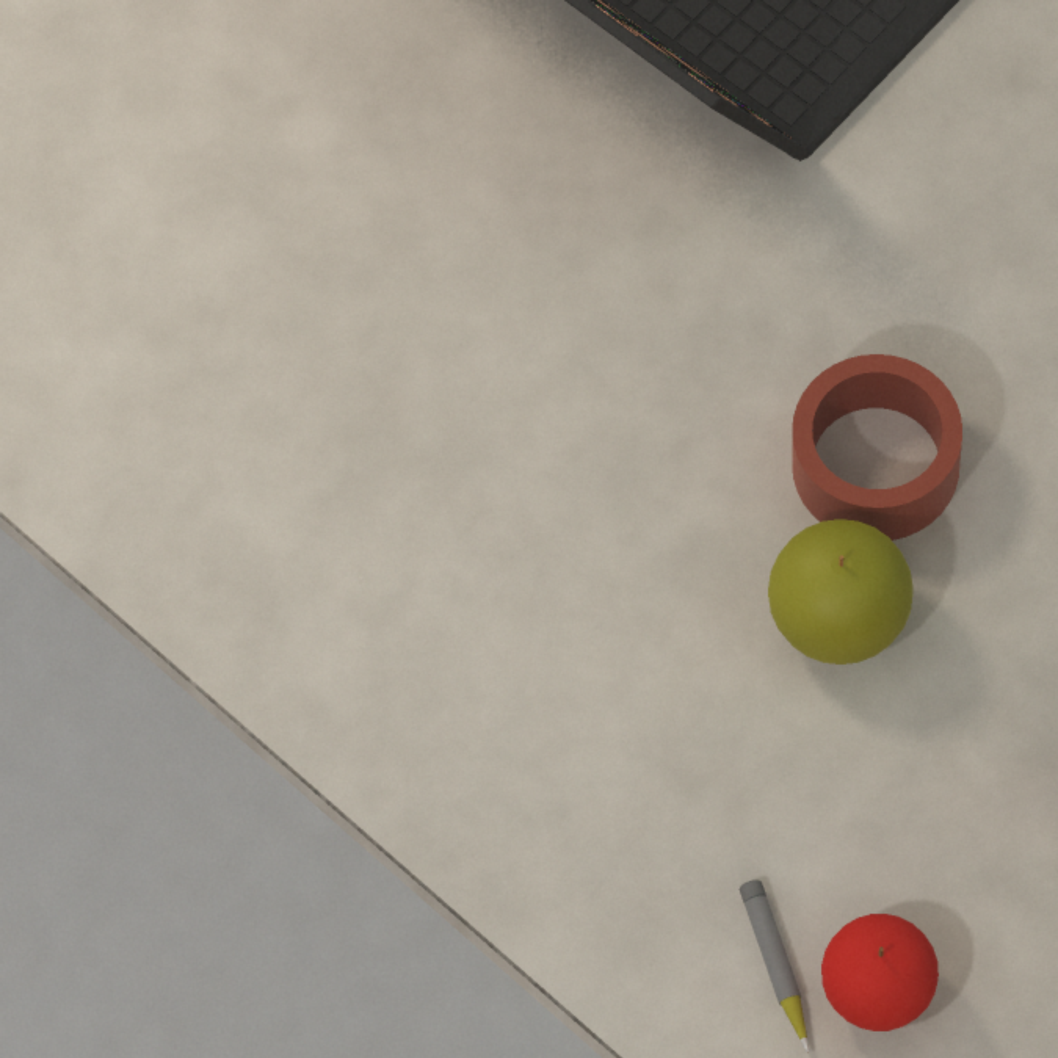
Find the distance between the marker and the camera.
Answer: around 2.33 metres
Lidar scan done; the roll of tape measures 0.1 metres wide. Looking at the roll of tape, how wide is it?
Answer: 0.1 metres
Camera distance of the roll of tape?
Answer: around 2.53 metres
